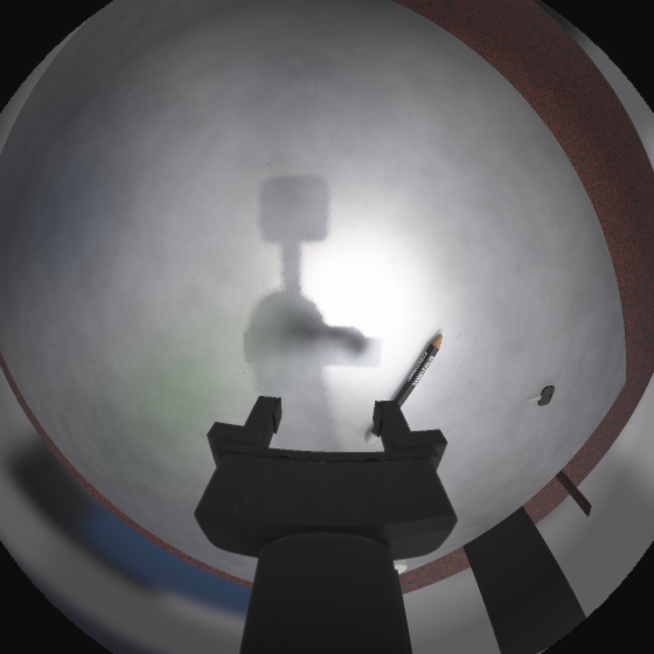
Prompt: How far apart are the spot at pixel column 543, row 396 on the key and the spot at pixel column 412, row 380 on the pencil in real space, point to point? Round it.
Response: That's roughly 20 centimetres.

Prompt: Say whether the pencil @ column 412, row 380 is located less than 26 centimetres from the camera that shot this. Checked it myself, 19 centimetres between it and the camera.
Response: yes

